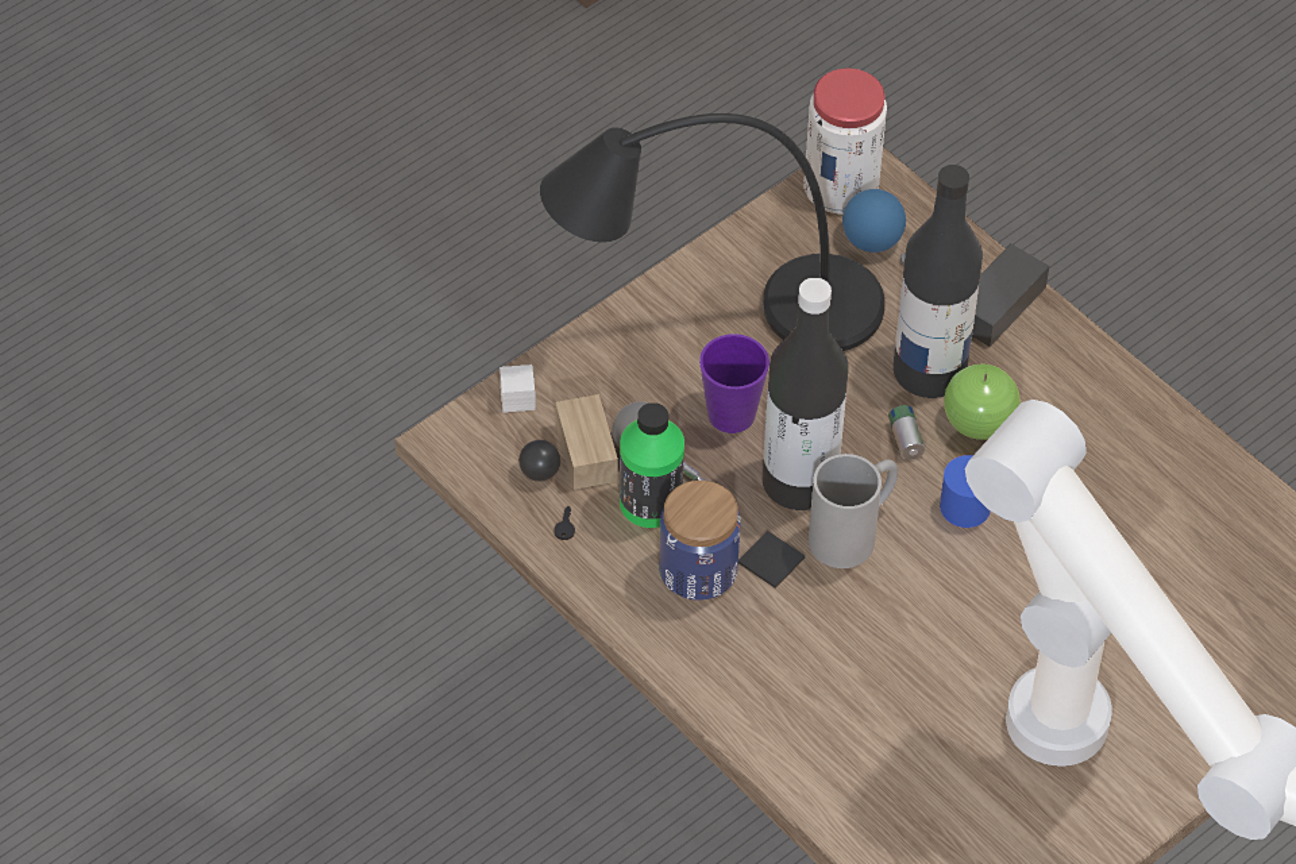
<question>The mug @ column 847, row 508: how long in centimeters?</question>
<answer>approximately 11 centimetres</answer>
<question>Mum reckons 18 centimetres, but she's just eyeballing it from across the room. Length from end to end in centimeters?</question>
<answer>approximately 11 centimetres</answer>
